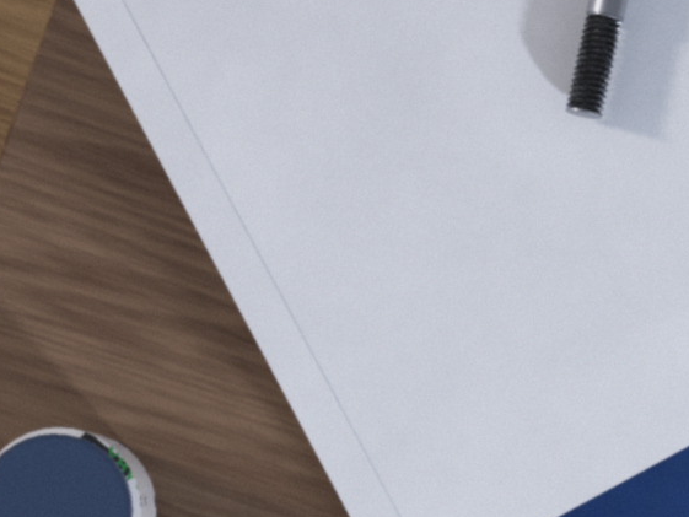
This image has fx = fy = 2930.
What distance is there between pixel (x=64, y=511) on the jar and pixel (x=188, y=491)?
Close to 120 millimeters.
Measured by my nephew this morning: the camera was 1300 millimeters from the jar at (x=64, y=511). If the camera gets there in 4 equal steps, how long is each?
Going by the figure you gave, it's 325 millimeters.
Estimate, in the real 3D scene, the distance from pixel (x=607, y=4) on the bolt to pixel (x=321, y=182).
It comes to 109 millimeters.
